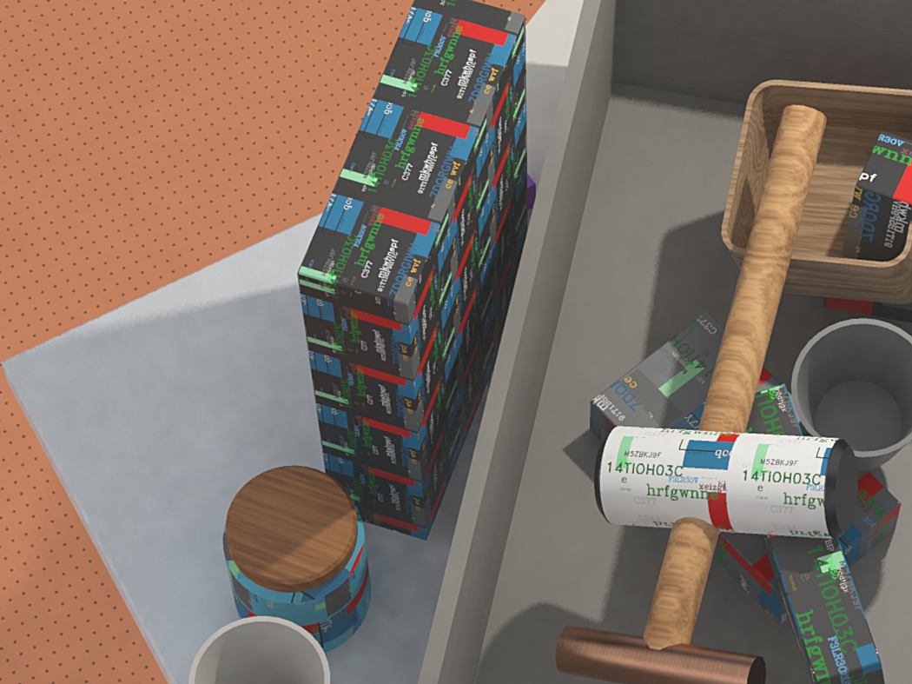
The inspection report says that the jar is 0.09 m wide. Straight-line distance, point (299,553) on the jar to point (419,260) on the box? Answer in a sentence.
I get 0.25 m.
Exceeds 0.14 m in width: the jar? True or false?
False.
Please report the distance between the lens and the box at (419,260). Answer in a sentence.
The depth is 1.85 m.
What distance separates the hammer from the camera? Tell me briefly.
1.99 m.
